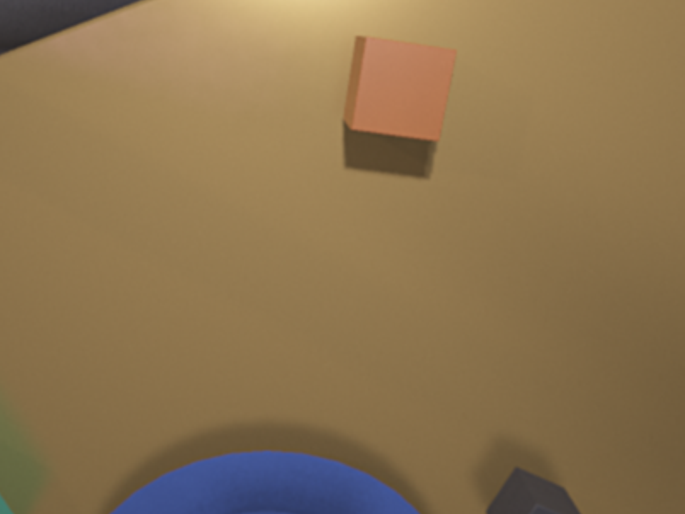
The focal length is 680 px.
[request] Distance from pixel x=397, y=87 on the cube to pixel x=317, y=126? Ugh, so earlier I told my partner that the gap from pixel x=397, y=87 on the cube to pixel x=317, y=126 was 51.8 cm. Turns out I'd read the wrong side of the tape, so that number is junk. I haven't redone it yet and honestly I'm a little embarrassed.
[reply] 5.8 cm.
